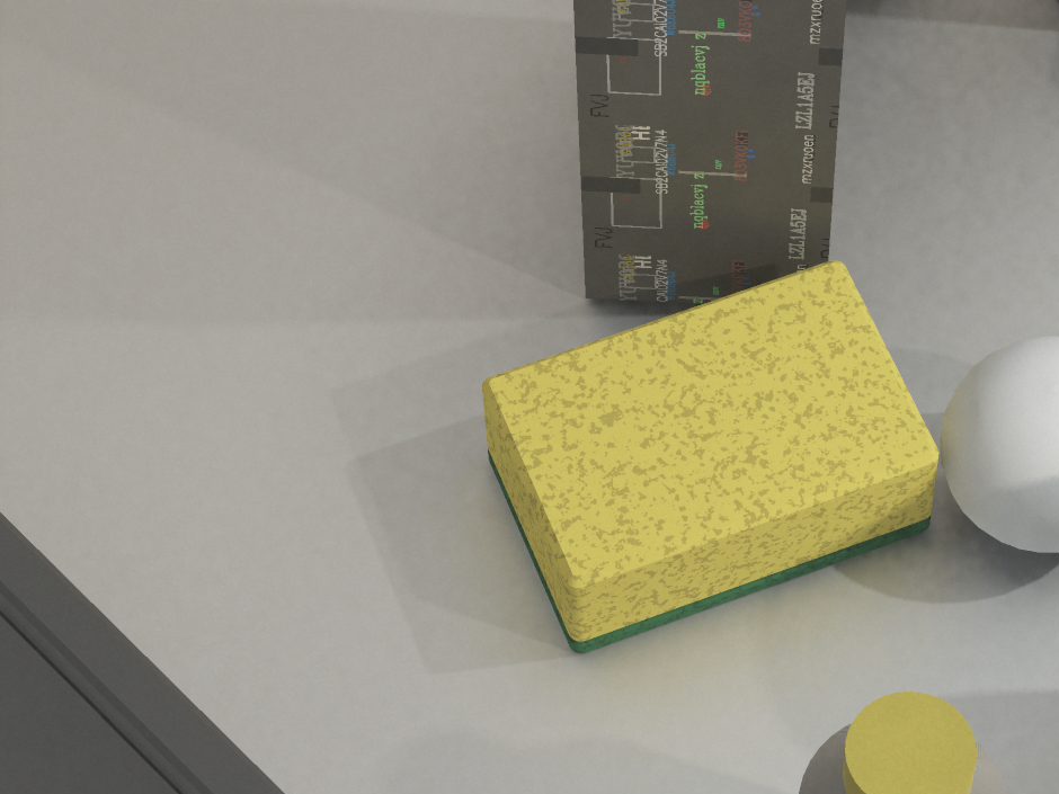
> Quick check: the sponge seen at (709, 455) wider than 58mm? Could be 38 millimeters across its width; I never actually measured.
yep
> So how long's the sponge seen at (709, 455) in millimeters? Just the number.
108
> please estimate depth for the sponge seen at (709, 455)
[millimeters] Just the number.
920
